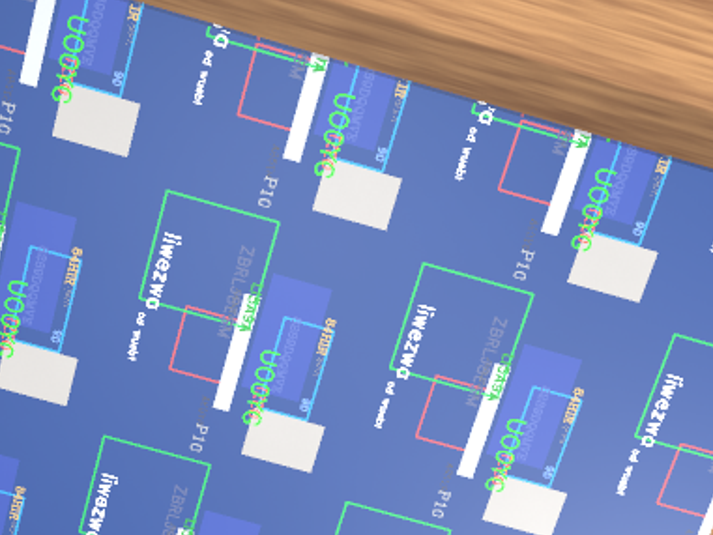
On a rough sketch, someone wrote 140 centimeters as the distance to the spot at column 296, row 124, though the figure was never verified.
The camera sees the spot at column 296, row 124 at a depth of 25 centimeters.
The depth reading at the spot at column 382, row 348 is 26 centimeters.
